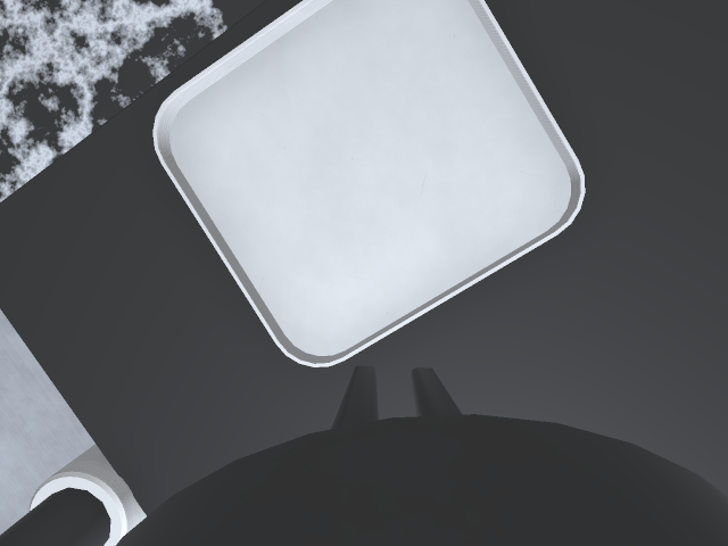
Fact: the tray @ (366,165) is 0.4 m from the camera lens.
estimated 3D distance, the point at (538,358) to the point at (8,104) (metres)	1.46
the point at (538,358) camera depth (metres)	0.41
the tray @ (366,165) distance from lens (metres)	0.4
